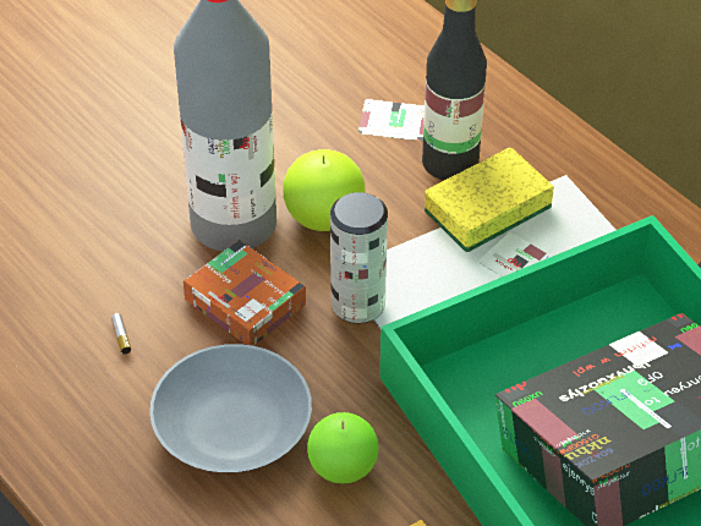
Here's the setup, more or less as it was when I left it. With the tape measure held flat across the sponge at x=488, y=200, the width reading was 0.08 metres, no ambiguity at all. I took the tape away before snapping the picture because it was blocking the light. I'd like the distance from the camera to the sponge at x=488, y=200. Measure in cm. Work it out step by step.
Physical size ≈ 8.0 cm, as given
Edge pixels: (472, 167), (506, 231)
Size in pixels = √((506 − 472)² + (231 − 167)²) = 72 px
Focal length ≈ 1750 px
Distance from the camera = focal length × physical size ÷ size in pixels = 1750 × 8.0 ÷ 72 = 194.4 cm
